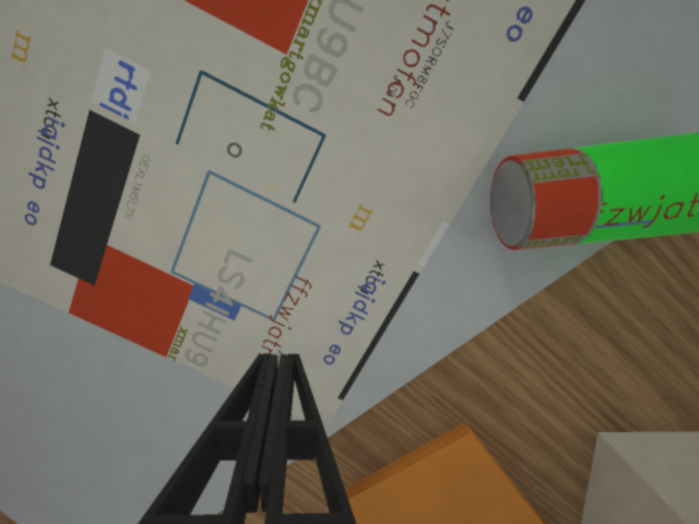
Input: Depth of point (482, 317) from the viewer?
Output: 4.7 in
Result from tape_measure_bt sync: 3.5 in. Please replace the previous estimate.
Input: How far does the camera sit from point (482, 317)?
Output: 3.5 in
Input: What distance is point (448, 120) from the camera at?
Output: 3 in
